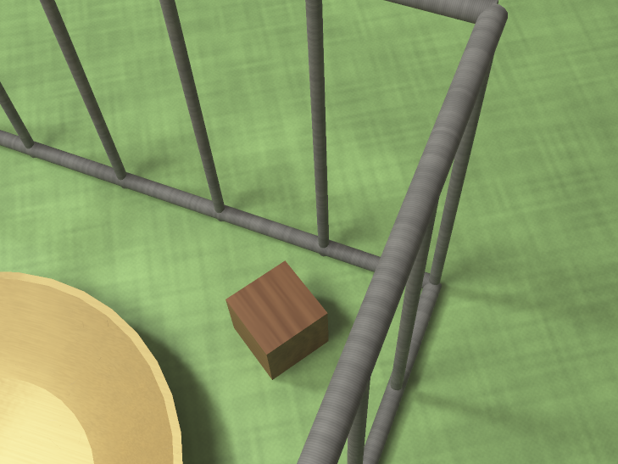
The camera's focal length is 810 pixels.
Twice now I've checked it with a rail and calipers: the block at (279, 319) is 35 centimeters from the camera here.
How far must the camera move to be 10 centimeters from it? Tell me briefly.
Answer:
It works out to 25 centimeters.
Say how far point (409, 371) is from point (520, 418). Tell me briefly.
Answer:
The 3D distance between point (409, 371) and point (520, 418) comes to 5.2 centimeters.
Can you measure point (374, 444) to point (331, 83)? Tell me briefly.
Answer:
Straight-line distance, point (374, 444) to point (331, 83): 20.6 centimeters.
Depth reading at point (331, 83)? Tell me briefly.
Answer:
The range from the camera to point (331, 83) is 45.4 centimeters.
